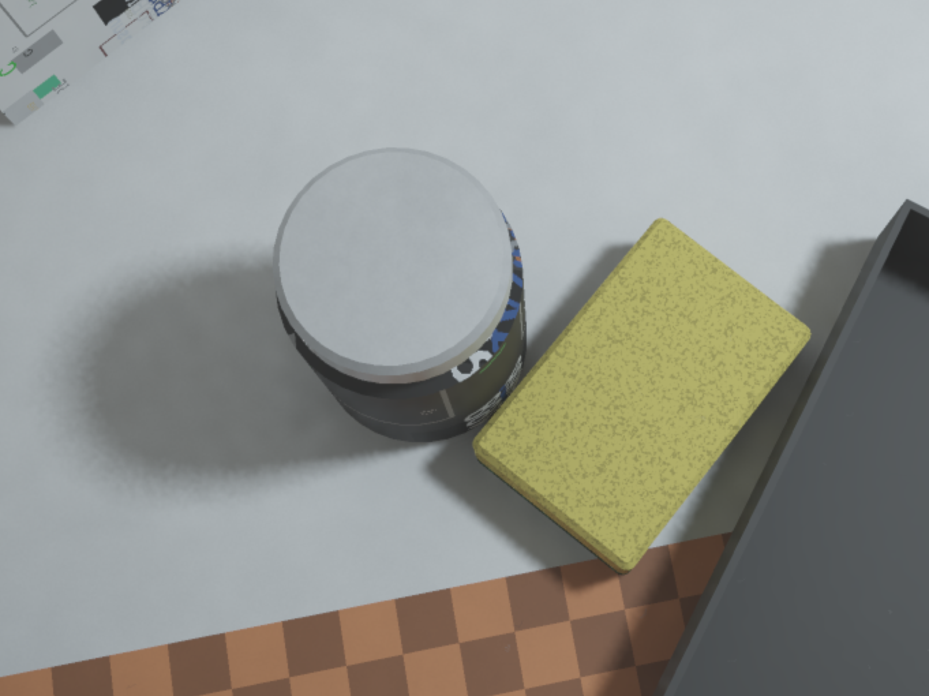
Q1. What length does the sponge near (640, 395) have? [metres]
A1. 0.093 meters

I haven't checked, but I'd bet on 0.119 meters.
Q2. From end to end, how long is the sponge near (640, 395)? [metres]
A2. 0.093 meters

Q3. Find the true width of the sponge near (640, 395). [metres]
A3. 0.059 meters

